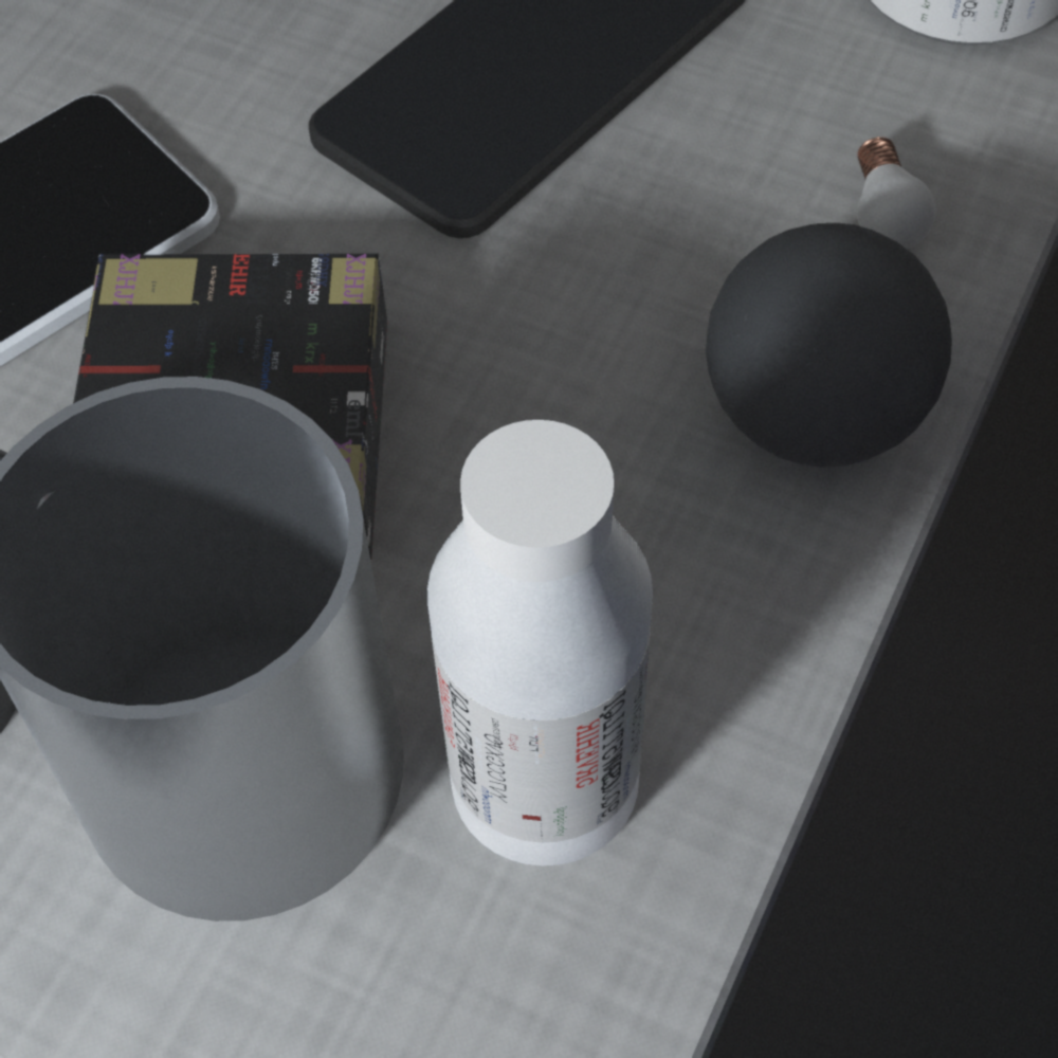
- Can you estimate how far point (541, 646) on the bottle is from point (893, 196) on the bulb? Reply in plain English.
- Measured in 3D, the distance from point (893, 196) on the bulb to point (541, 646) on the bottle is 9.4 inches.
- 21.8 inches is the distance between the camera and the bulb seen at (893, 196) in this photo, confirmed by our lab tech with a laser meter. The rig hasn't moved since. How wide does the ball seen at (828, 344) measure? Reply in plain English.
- Width-wise, the ball seen at (828, 344) comes in at 2.5 inches.
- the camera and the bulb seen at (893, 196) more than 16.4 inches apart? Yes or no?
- Yes.
